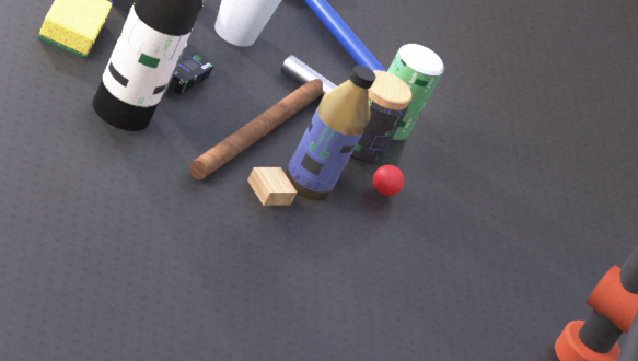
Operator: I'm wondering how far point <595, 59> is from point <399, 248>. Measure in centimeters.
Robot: 77 centimetres.
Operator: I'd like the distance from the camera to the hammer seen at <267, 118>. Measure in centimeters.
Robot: 246 centimetres.
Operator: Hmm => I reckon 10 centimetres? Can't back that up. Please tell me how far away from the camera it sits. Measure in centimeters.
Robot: 246 centimetres.
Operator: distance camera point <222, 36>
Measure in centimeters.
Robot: 261 centimetres.
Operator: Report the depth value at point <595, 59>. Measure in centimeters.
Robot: 303 centimetres.
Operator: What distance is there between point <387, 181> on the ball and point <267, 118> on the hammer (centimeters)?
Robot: 18 centimetres.
